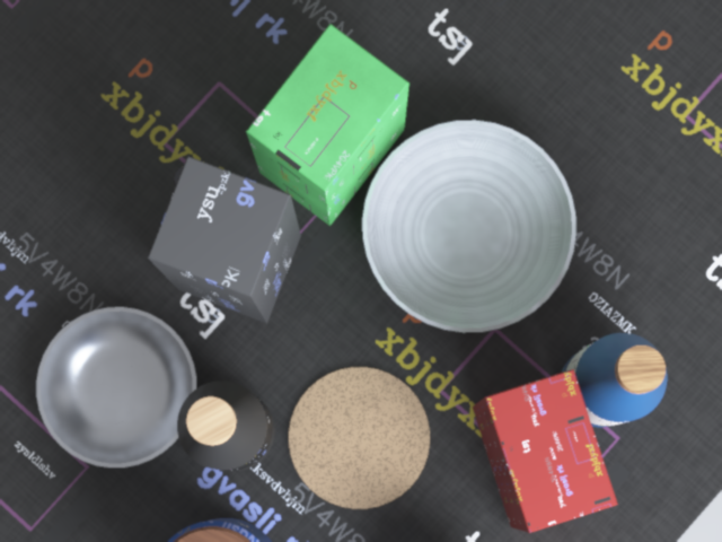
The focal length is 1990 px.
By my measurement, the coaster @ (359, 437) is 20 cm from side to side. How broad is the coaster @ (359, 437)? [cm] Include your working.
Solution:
Actual span = 20.0 cm, as given
Answer: 20.0 cm
